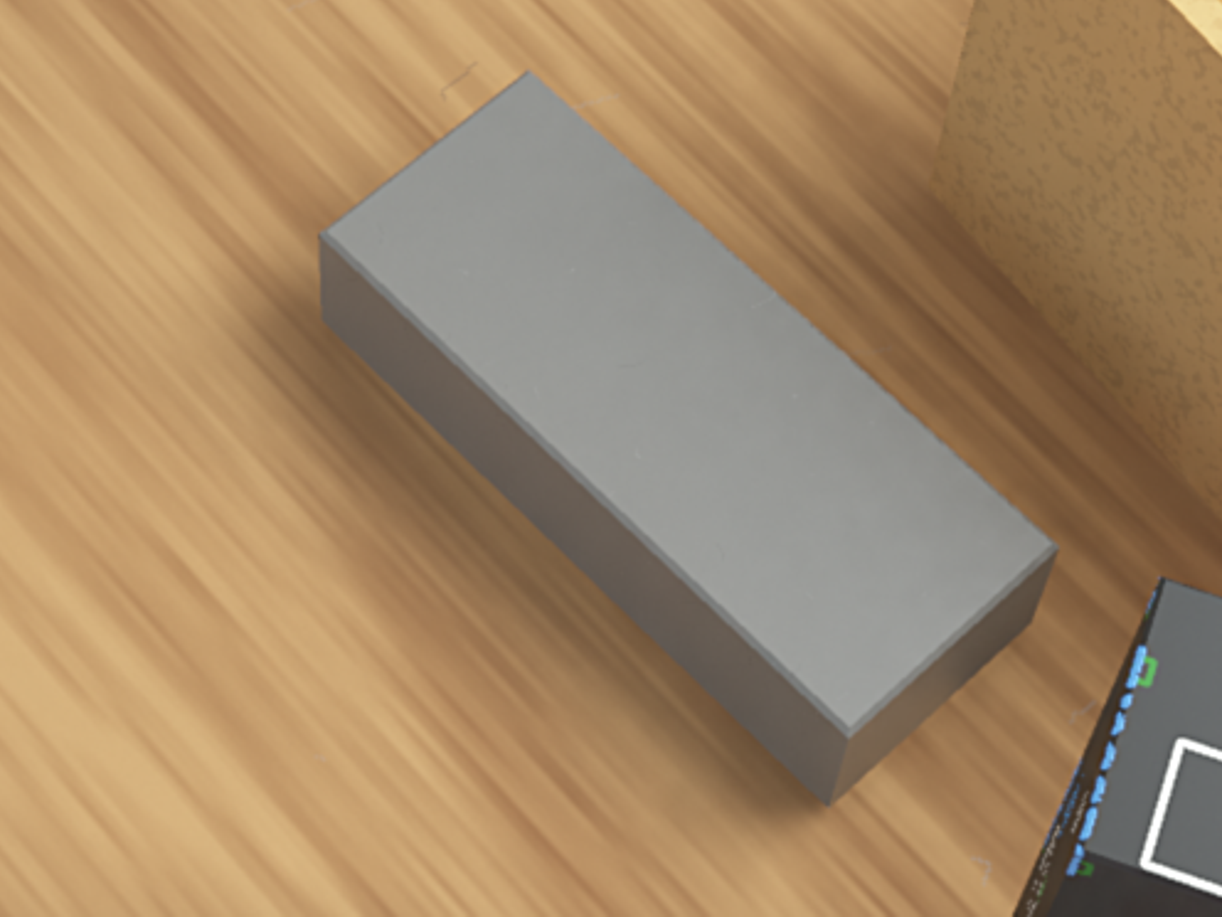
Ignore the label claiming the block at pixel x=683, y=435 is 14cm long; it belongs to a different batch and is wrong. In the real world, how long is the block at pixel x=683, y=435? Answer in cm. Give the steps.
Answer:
Depth ≈ 69.0 cm
Endpoints: (409, 162), (956, 689)
Span in the image = √((956 − 409)² + (689 − 162)²) = 760 px
Focal length ≈ 3600 px
Physical span = depth × span in the image / focal length = 69.0 × 760 / 3600 = 14.6 cm
